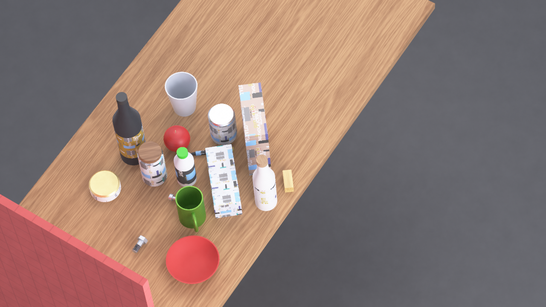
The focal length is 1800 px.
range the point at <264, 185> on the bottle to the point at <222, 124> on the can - 0.8 ft.
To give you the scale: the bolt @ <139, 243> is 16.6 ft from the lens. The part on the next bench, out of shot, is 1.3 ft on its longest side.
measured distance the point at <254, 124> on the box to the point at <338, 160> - 4.3 ft.
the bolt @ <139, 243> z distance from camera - 16.6 ft.
